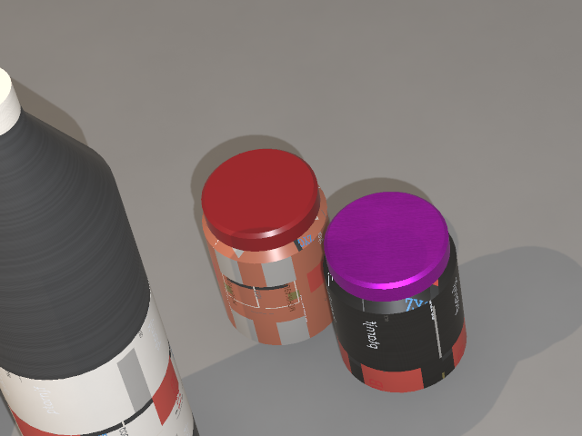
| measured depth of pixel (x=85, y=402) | 92.3 cm |
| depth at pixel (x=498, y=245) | 111.6 cm |
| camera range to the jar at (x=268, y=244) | 102 cm |
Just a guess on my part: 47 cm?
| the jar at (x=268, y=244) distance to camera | 102 cm |
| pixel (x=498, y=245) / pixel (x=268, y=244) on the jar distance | 16.5 cm |
